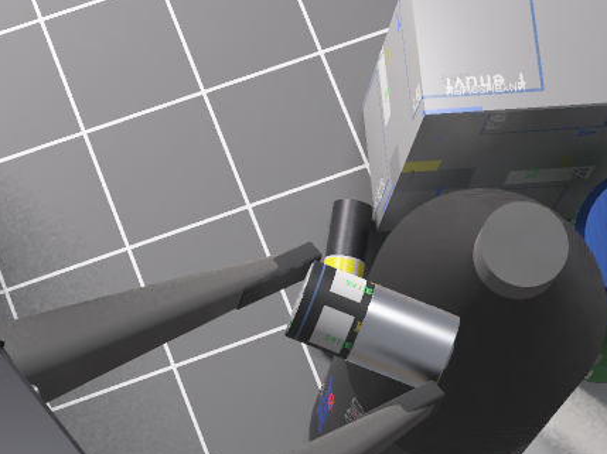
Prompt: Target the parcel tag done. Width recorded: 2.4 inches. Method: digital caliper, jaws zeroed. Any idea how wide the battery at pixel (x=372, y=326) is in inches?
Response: 1 inch

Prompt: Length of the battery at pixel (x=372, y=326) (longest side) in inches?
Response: I'd put the battery at pixel (x=372, y=326) at 2 inches.

